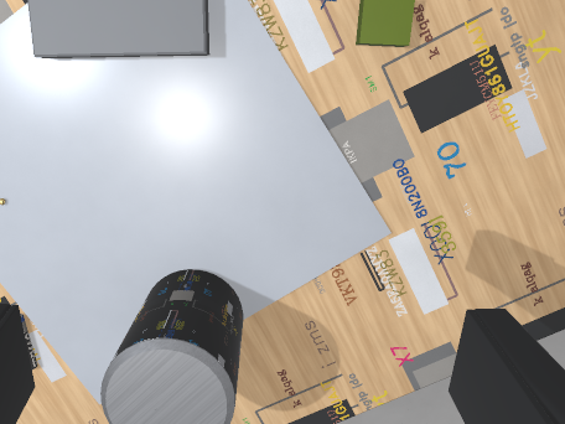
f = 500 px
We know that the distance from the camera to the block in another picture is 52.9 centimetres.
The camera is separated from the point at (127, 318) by 37.2 centimetres.
